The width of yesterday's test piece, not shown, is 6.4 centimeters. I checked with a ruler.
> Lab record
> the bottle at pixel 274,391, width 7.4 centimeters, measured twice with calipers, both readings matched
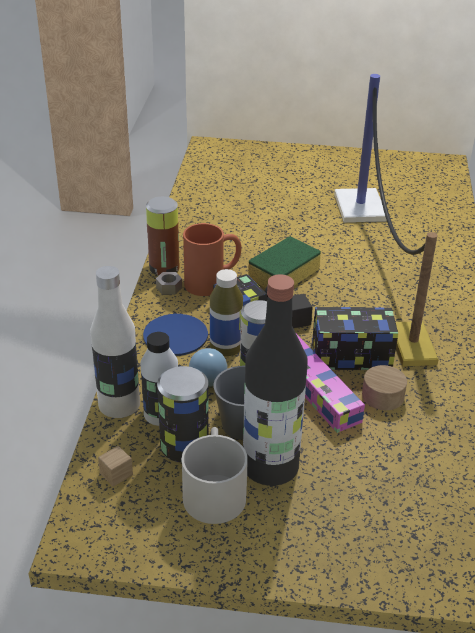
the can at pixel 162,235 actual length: 13 centimeters
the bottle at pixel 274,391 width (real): 7.4 centimeters
